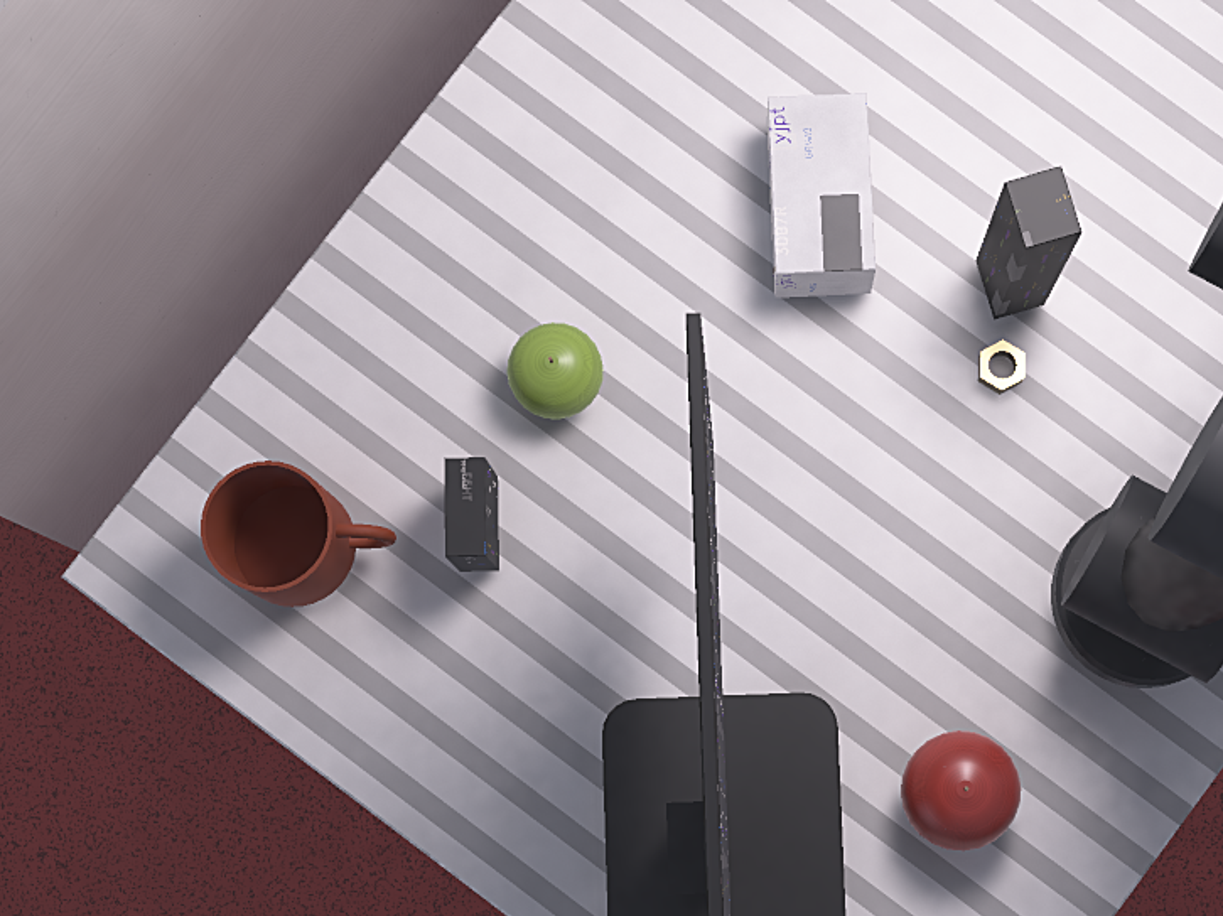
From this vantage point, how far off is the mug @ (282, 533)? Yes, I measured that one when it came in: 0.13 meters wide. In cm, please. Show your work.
Actual size = 13.0 cm (from the question)
Edges: (212, 490), (342, 577)
Size in pixels = √((342 - 212)² + (577 - 490)²) = 156 px
Focal length ≈ 2340 px
Distance from the camera = focal length × actual size / size in pixels = 2340 × 13.0 / 156 = 195.0 cm
